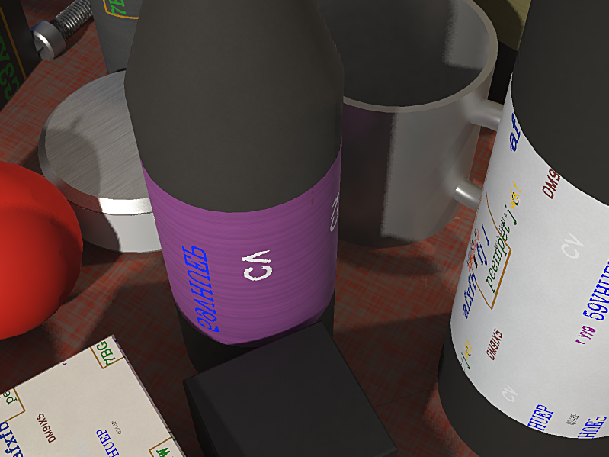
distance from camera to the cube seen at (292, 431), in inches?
10.2
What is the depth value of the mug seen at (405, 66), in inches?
15
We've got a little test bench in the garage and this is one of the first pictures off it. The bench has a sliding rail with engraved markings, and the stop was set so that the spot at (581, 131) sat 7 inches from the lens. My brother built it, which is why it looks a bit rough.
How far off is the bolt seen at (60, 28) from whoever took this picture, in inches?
17
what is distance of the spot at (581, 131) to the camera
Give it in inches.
7
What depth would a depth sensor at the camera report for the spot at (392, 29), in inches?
14.4
